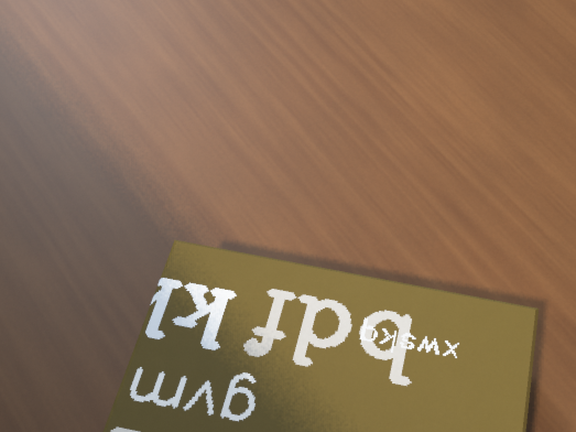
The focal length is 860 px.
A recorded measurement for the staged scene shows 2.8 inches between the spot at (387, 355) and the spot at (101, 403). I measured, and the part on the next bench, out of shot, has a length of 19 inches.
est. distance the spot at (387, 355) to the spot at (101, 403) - 2.8 inches
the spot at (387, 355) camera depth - 7.1 inches
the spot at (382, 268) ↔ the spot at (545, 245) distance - 1.7 inches
